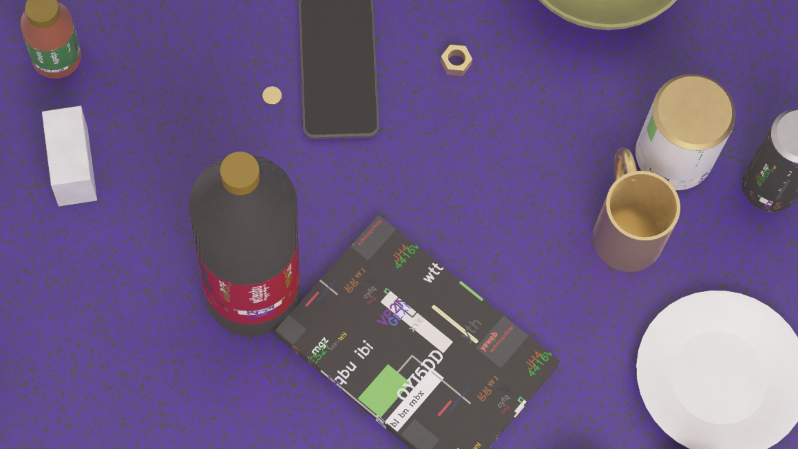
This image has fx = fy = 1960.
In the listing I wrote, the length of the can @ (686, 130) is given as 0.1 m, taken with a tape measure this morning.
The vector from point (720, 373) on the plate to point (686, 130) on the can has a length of 0.2 m.
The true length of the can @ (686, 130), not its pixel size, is 0.1 m.
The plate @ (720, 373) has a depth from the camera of 1.7 m.
